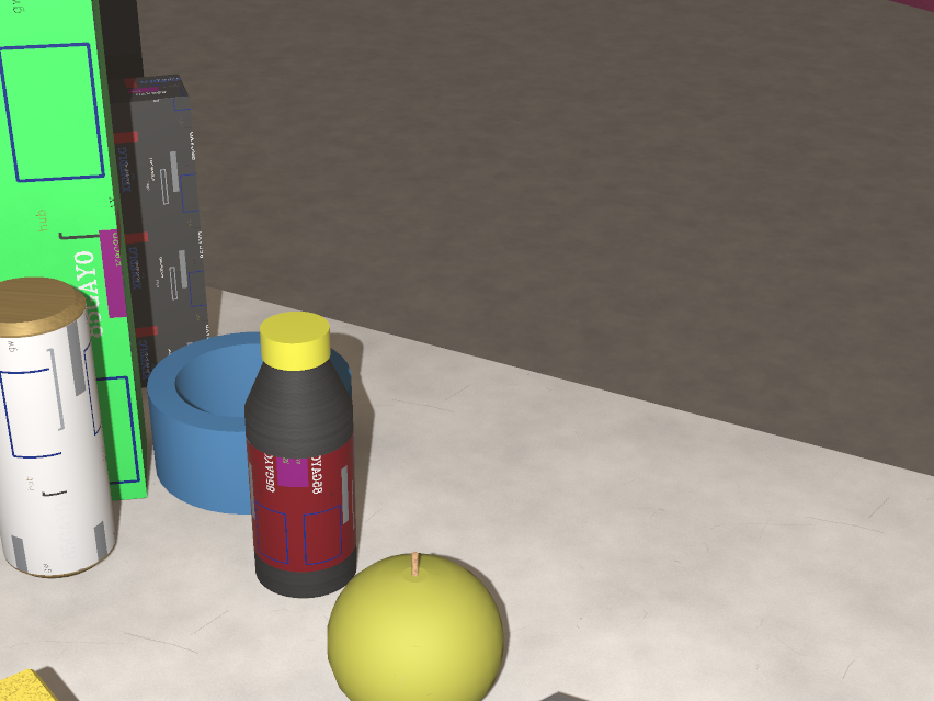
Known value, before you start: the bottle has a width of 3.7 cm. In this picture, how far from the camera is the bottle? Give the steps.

Real size ≈ 3.7 cm (given)
Edge pixels: (248, 457), (353, 452)
Apparent size = √((353 − 248)² + (457 − 452)²) = 105 px
Focal length ≈ 1510 px
Distance = focal length × real size / apparent size = 1510 × 3.7 / 105 = 53.2 cm
